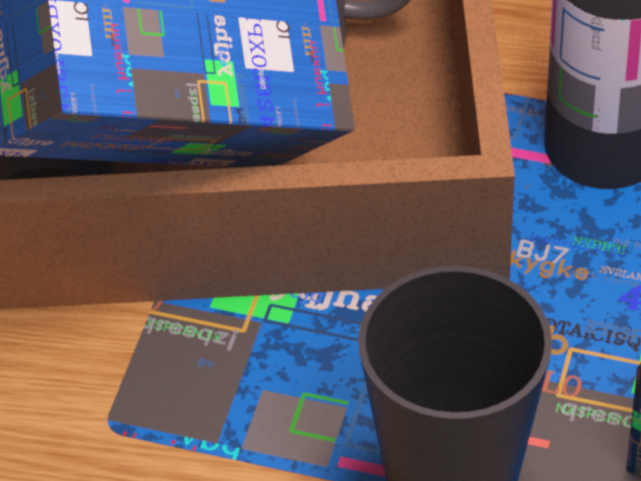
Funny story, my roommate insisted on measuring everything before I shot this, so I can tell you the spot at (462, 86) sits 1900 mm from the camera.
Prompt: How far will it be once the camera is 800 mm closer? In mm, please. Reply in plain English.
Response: It works out to 1100 mm.

